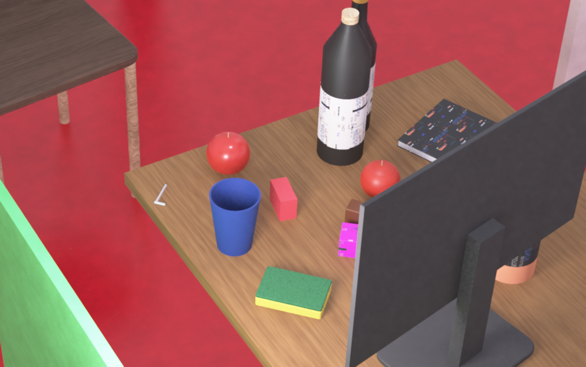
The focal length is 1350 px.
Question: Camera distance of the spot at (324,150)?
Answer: ~2.51 m

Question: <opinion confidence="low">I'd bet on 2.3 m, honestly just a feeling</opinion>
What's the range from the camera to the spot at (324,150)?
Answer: ~2.51 m

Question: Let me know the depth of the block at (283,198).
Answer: ~2.37 m

